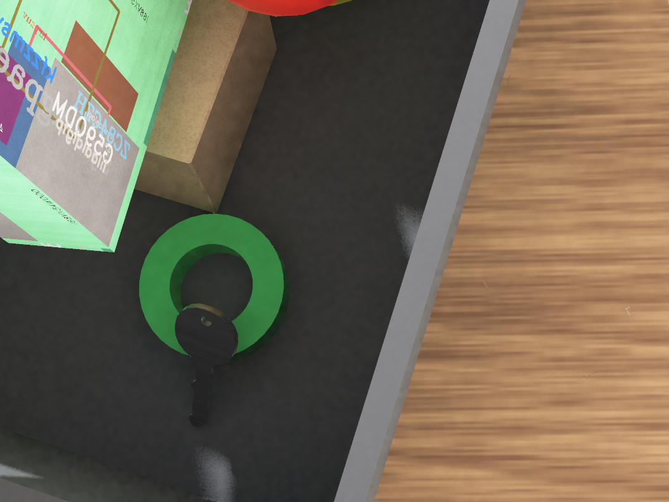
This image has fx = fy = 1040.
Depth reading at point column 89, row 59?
approx. 29.6 centimeters
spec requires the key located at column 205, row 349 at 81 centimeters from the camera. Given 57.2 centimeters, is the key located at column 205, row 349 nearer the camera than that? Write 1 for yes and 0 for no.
1
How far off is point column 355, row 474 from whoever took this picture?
approx. 28.1 centimeters
